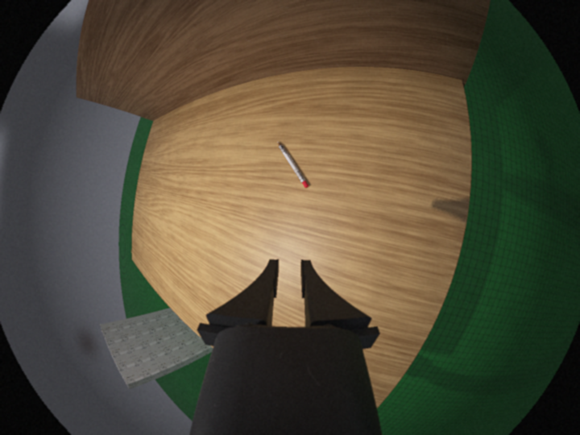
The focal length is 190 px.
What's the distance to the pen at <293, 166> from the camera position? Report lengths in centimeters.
36.5 centimeters
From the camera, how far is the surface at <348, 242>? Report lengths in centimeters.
31.9 centimeters
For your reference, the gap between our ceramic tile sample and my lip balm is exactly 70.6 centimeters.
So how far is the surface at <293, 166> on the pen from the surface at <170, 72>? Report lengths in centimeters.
50.6 centimeters
